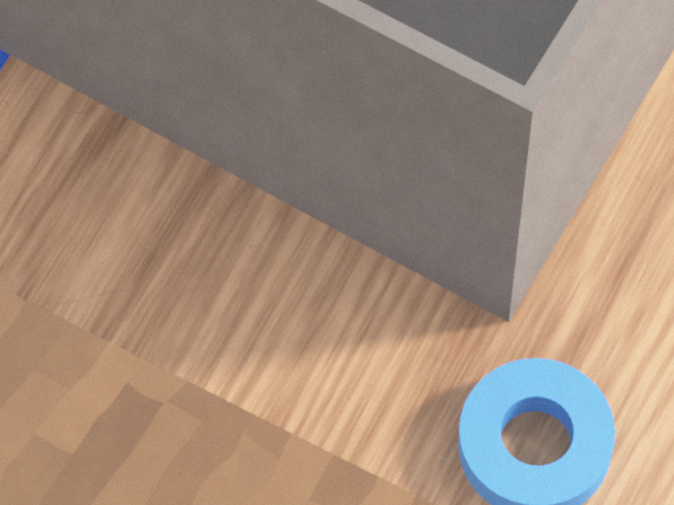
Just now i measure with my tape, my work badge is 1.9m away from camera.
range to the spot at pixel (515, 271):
1.27m
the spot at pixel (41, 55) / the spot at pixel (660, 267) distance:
0.3m
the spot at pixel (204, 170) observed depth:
1.36m
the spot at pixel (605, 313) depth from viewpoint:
1.33m
